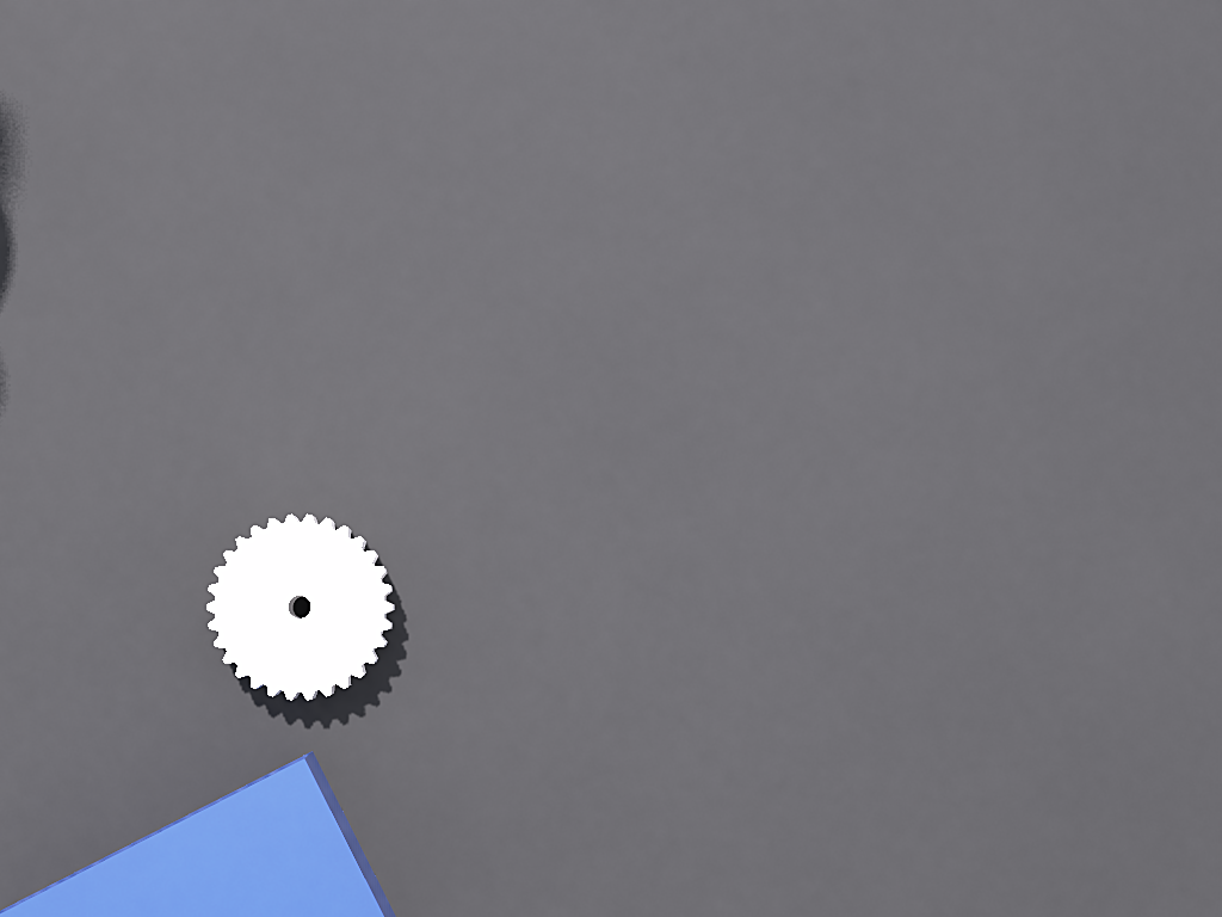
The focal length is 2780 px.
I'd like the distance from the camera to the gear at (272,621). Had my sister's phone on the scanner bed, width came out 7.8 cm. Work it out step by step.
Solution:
True size ≈ 4.6 cm
Endpoints: (207, 607), (394, 607)
Size in the image = 394 - 207 = 187 px
Depth = focal length * true size / size in the image = 2780 * 4.6 / 187 = 68.4 cm
